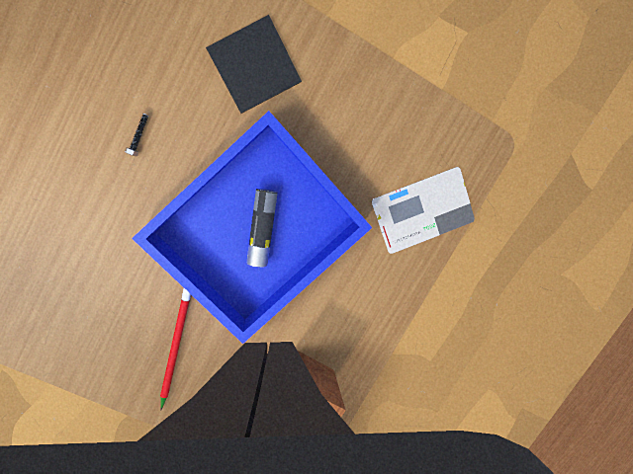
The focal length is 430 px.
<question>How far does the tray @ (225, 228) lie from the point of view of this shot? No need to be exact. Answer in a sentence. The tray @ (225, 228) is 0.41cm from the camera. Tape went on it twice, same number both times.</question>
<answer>It looks closer to 37cm, so I'd double-check that 0.41cm.</answer>
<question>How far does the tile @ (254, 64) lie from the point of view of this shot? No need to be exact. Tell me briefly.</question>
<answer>Somewhere near 35cm.</answer>
